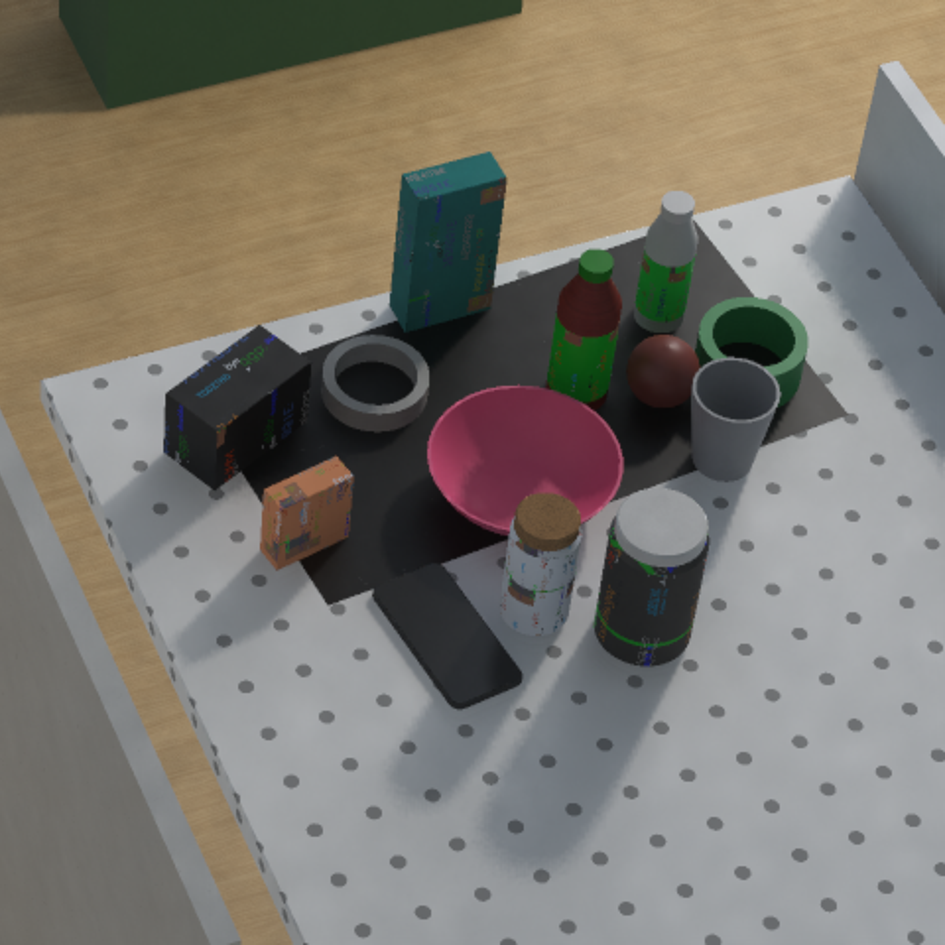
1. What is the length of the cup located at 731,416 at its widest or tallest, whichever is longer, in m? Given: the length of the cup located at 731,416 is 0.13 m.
0.13 m
